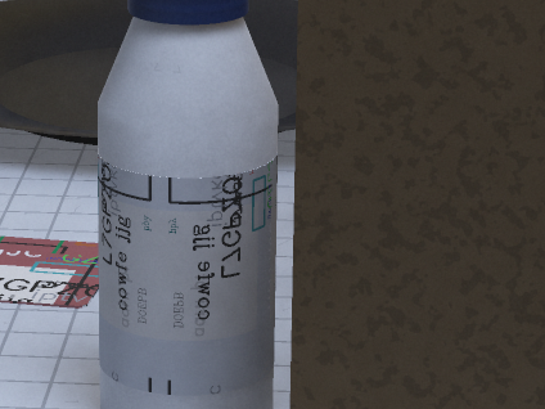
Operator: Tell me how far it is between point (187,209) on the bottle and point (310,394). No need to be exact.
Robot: 13 centimeters
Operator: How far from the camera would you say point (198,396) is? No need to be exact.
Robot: 56 centimeters
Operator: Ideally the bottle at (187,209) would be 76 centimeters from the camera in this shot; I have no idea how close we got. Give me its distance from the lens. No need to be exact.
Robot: 54 centimeters
